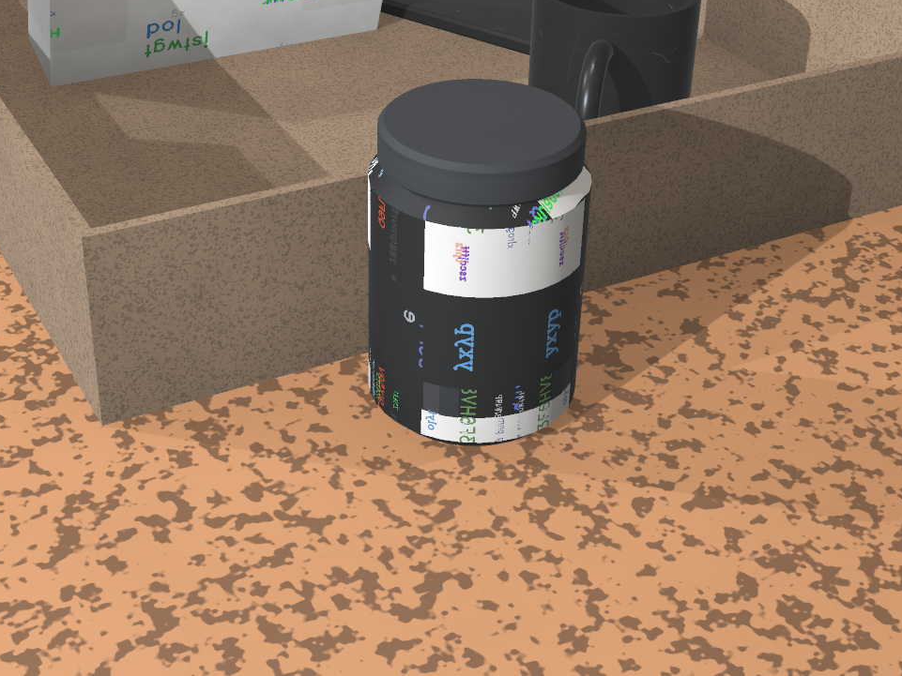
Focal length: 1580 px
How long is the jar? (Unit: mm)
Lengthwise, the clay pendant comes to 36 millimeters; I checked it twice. 124 millimeters.
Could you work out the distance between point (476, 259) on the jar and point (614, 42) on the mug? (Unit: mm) 199 millimeters.
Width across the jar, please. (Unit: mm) 72 millimeters.
